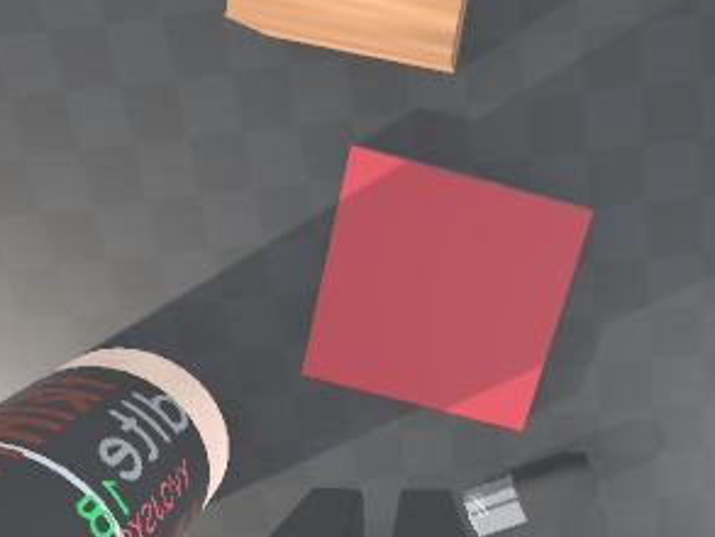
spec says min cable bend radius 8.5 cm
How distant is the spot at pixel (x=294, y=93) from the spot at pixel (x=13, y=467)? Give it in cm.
10.5
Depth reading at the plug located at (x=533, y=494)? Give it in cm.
17.7
